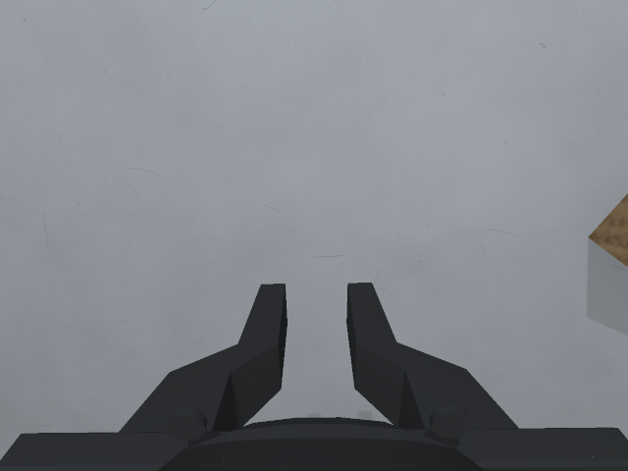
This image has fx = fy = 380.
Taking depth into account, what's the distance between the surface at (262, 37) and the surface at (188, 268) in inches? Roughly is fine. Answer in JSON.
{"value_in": 4}
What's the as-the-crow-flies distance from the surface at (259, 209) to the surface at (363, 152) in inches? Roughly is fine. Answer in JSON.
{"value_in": 2}
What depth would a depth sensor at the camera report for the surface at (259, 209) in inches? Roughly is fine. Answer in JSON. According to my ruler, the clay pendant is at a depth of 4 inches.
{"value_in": 6}
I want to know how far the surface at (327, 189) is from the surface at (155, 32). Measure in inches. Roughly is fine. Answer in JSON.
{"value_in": 3}
